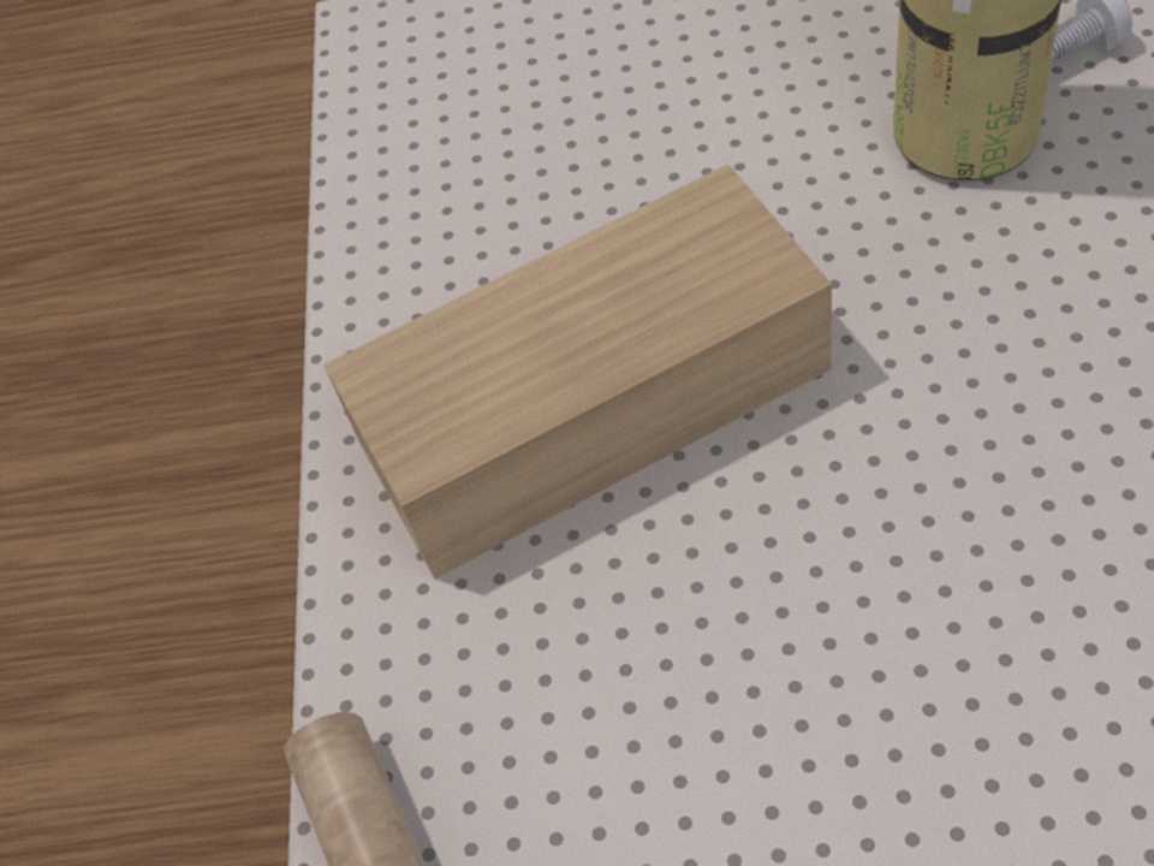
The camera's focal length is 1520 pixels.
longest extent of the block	15.3 centimetres
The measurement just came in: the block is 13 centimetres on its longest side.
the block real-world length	13 centimetres
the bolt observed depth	48.3 centimetres
